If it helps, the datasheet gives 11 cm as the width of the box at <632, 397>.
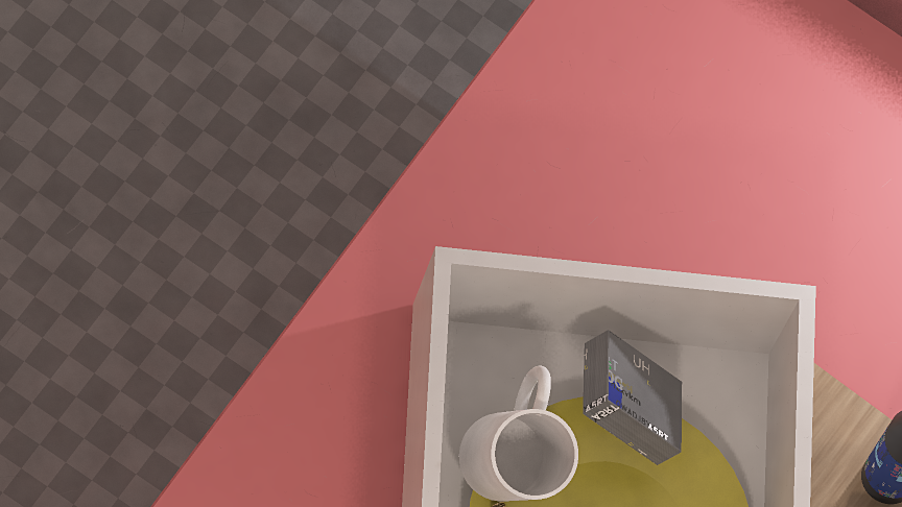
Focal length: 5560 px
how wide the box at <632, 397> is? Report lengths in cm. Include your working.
Actual size = 11.0 cm (given)
No estimate is needed, so the answer is 11.0 cm.
